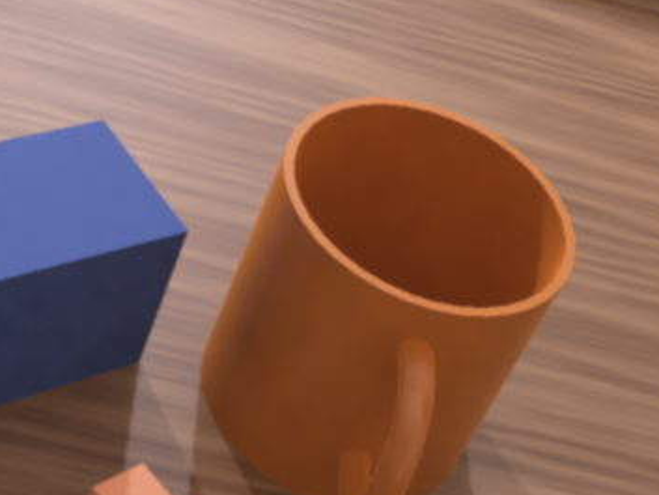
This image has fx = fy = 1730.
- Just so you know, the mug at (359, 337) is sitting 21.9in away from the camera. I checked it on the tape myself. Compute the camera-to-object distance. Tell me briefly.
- Measured from the camera, the mug at (359, 337) is 21.9in away.
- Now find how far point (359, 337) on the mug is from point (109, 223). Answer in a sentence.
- The distance from point (359, 337) on the mug to point (109, 223) is 3.6in.
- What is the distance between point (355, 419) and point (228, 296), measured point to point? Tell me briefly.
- Straight-line distance, point (355, 419) to point (228, 296): 2.7in.
